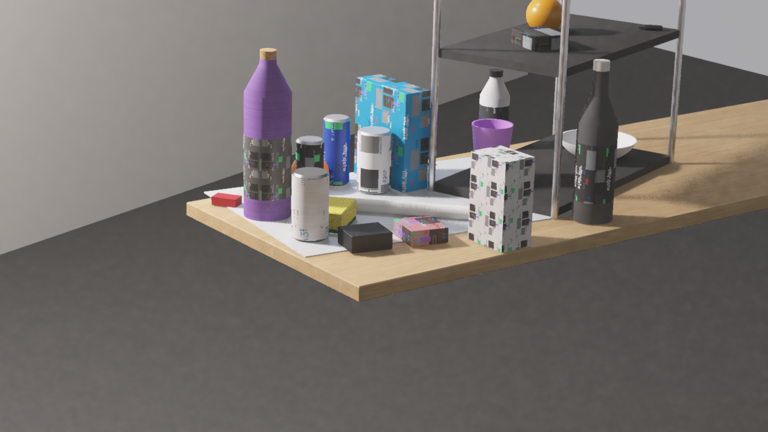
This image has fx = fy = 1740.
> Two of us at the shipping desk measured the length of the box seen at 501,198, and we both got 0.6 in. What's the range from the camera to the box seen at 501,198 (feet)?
~9.9 ft
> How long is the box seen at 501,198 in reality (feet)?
Roughly 0.6 ft. The 0.6 in figure must have the wrong number or unit.
